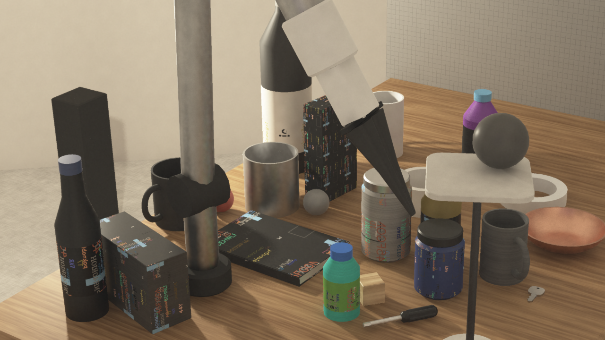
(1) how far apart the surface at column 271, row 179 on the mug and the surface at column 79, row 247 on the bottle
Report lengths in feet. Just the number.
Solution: 1.3
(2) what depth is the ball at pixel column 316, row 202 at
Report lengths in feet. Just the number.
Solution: 5.7
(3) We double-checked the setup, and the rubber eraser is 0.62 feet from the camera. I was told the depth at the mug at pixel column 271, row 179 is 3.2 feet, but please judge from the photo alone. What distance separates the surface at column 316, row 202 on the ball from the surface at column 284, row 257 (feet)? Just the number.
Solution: 0.5
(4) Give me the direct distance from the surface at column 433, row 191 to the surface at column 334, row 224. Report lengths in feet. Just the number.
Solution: 1.6
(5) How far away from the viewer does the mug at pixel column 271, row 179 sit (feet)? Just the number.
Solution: 5.7
